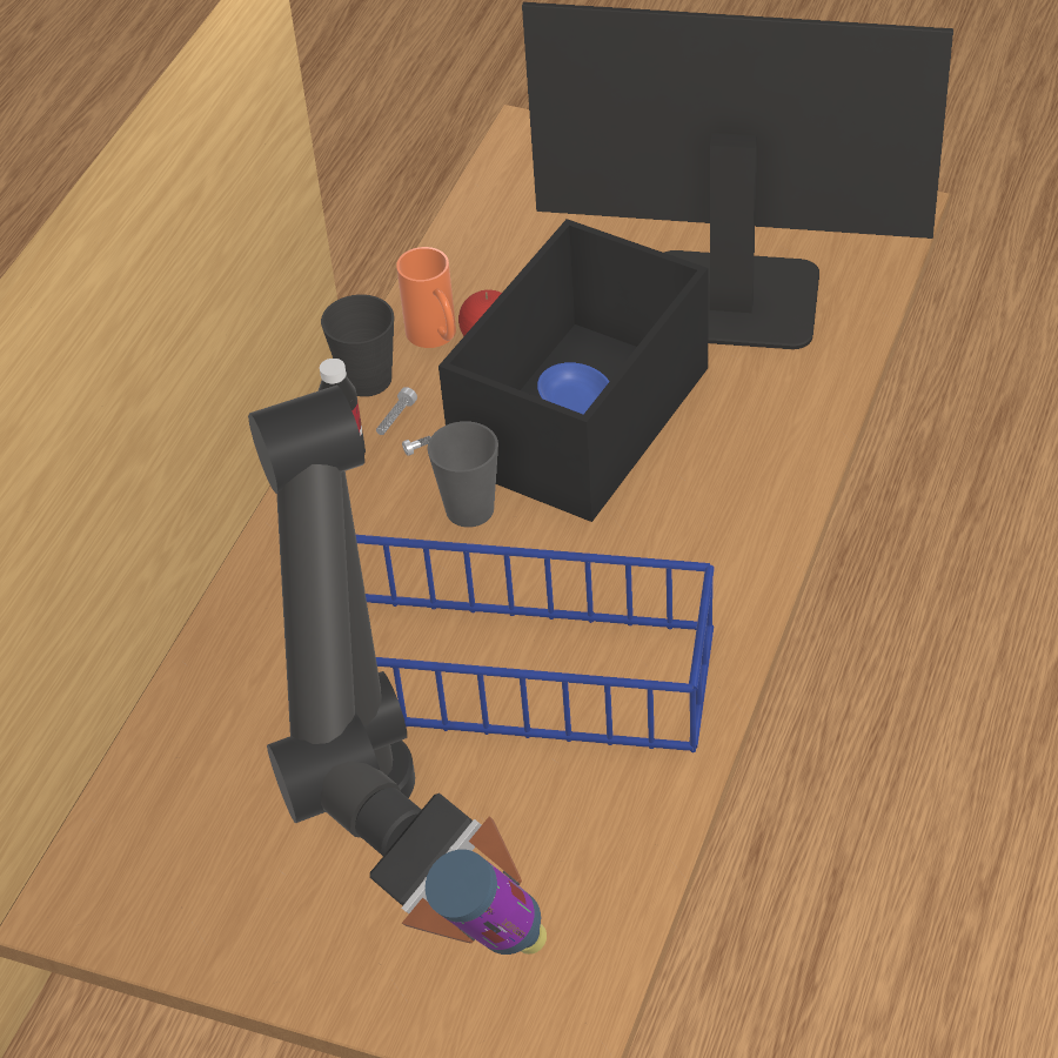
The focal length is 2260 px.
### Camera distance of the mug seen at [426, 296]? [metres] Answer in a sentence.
The scene depth at the mug seen at [426, 296] is 2.85 m.

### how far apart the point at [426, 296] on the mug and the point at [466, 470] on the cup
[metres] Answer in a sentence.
The direct distance between the point at [426, 296] on the mug and the point at [466, 470] on the cup works out to 0.33 m.

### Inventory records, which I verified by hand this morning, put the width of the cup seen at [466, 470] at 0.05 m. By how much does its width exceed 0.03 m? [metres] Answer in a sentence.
That would be 0.02 m.

